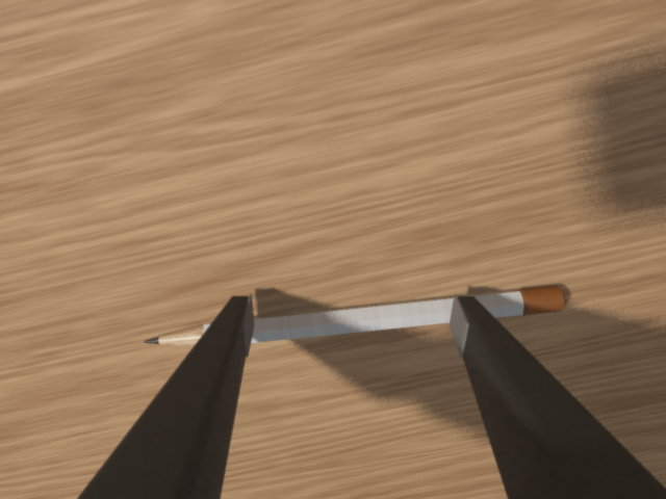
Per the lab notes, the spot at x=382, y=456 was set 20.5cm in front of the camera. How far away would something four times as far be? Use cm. 82
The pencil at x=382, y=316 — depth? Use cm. 15.6
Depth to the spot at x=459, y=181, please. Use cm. 14.2
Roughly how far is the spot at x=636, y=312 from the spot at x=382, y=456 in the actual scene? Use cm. 11.8
